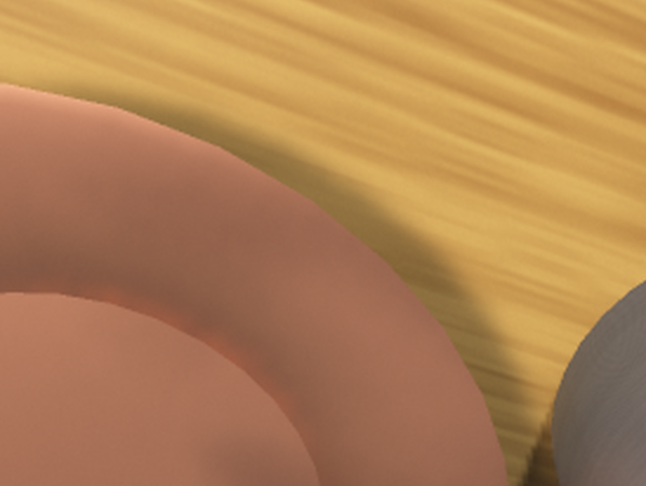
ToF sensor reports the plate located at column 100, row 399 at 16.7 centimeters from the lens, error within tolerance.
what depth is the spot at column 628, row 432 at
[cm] 12.2 centimeters
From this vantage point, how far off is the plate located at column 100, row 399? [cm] 16.7 centimeters
